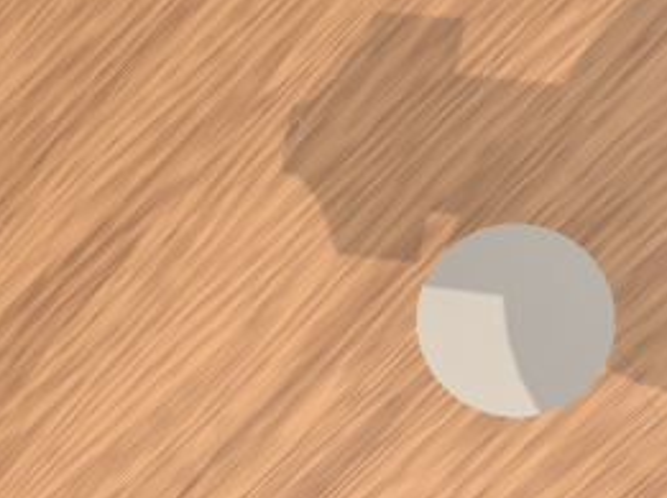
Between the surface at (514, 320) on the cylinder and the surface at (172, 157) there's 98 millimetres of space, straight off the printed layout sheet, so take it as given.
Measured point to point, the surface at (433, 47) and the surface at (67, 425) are 135 millimetres apart.
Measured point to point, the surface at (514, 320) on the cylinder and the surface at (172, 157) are 98 millimetres apart.
